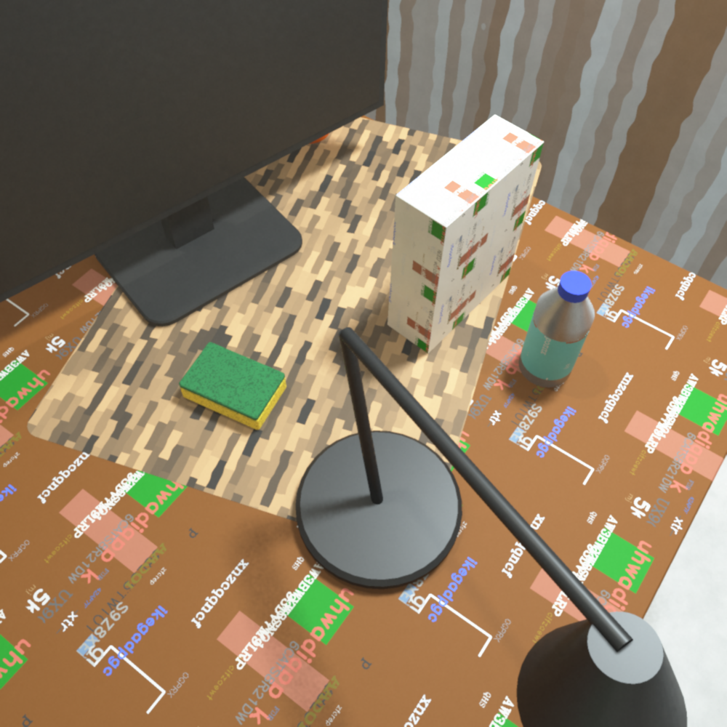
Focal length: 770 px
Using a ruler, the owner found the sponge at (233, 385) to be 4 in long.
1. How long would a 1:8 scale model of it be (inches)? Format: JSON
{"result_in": 0.5}
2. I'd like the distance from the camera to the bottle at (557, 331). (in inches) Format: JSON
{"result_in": 30.7}
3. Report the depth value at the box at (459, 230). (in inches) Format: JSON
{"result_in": 29.3}
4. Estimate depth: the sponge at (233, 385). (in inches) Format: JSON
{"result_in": 32.6}
